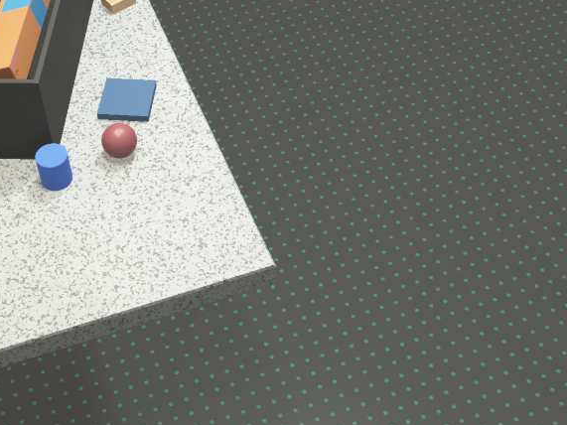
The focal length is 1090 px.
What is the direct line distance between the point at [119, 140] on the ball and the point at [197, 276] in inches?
7.3
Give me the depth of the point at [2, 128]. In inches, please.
46.2
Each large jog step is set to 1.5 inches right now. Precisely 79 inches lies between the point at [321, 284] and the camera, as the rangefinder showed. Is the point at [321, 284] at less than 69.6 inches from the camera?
no
